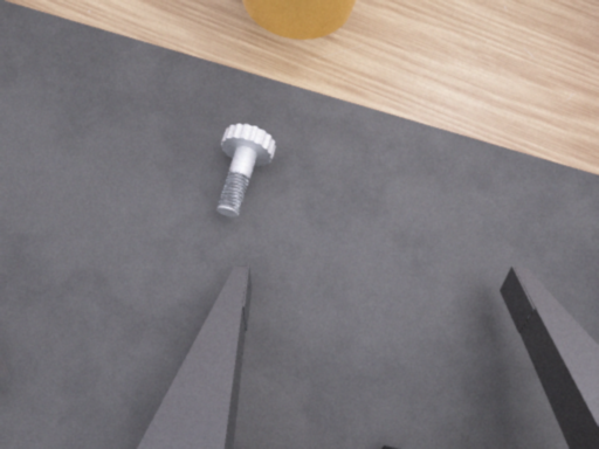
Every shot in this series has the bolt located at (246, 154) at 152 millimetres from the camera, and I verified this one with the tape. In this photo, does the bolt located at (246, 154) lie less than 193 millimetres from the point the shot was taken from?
Yes
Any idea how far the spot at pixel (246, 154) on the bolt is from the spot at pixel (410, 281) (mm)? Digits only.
74
